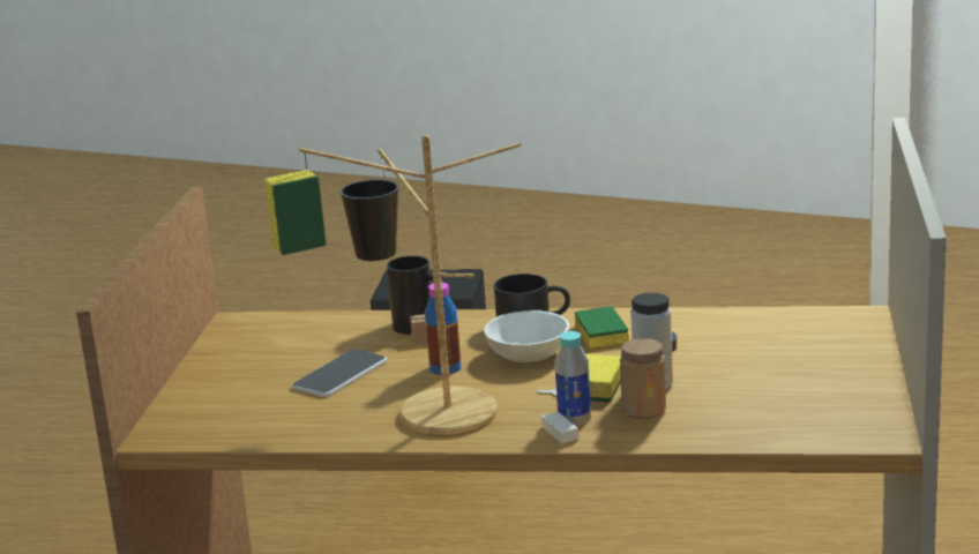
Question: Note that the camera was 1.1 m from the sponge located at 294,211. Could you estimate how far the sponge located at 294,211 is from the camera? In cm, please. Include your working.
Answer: Depth = 110.0 cm (as stated)
There's nothing to calculate: the depth is 110.0 cm.
